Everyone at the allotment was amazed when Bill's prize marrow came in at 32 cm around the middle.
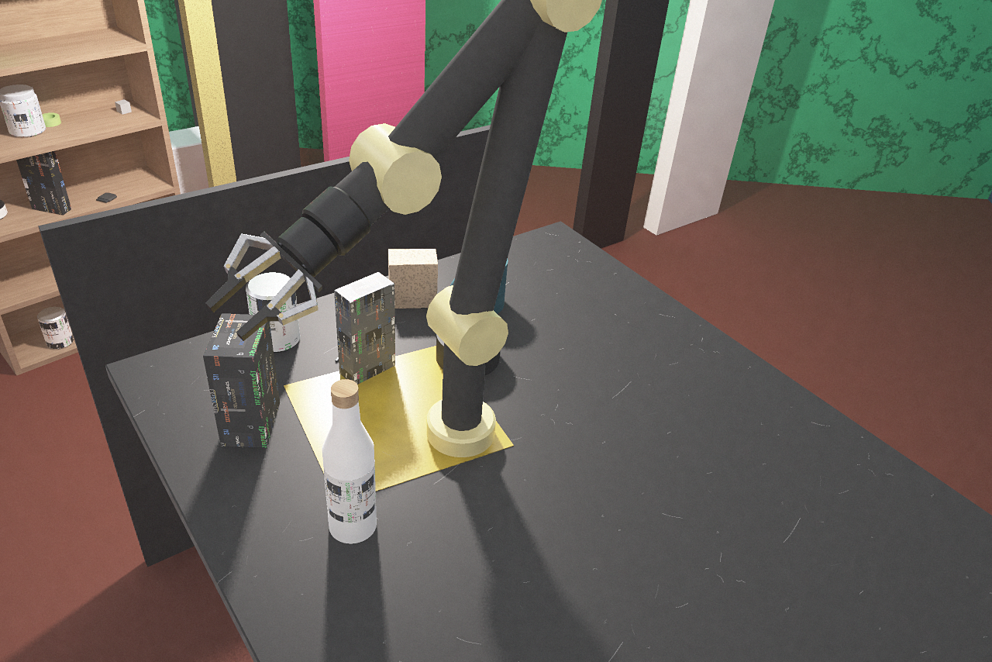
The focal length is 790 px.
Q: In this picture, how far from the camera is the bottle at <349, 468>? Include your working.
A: Physical size ≈ 5.7 cm
Edges: (323, 462), (374, 460)
Size in pixels = √((374 − 323)² + (462 − 460)²) = 51 px
Distance = focal length × physical size ÷ size in pixels = 790 × 5.7 ÷ 51 = 88.3 cm
